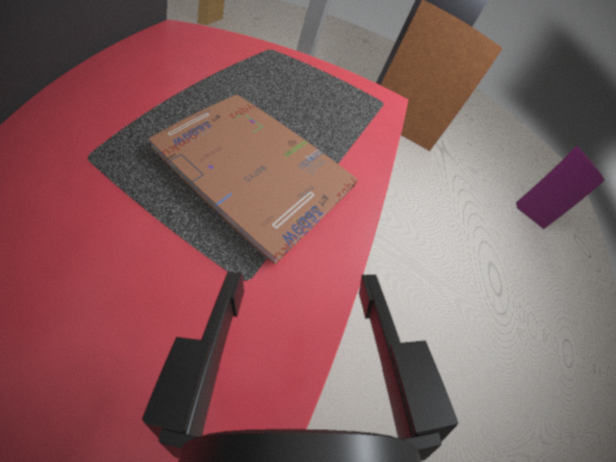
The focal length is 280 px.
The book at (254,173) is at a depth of 303 mm.
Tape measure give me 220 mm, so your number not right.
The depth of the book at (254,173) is 220 mm.
